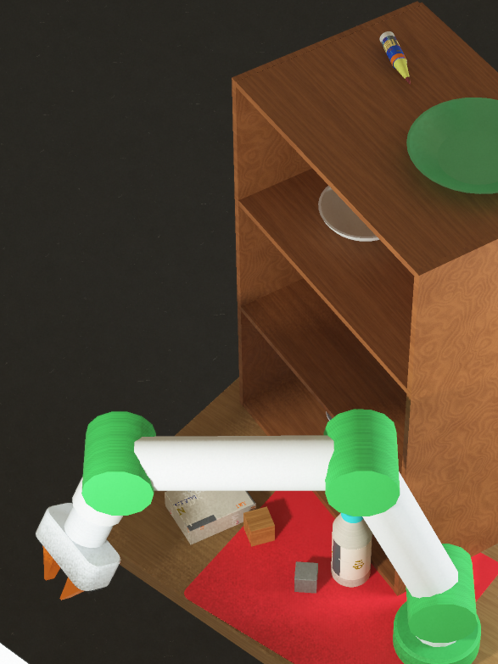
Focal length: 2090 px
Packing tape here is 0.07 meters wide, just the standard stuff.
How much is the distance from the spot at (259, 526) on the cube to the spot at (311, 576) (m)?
about 0.1 meters
